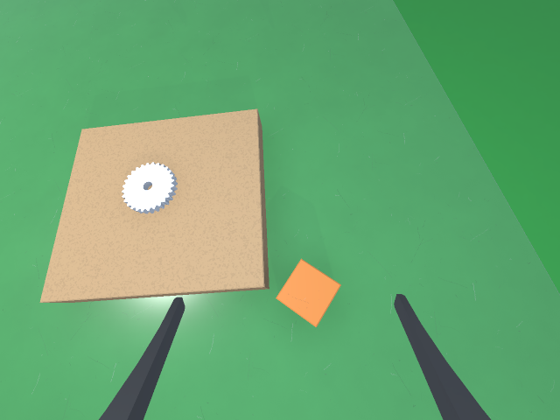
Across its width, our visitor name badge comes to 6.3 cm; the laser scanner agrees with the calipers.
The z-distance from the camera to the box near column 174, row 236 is 24.4 cm.
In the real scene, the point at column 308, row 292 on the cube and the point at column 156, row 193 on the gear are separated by 17 cm, point to point.
